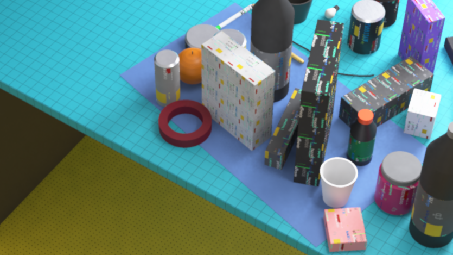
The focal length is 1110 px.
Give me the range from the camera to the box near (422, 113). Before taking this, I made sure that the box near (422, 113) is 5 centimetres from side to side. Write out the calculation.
True size = 5.0 cm (from the question)
Endpoints: (408, 110), (435, 117)
Size in the image = sqrt((435 - 408)^2 + (117 - 110)^2) = 28 px
Distance from the camera = focal length * true size / size in the image = 1110 * 5.0 / 28 = 198.2 cm
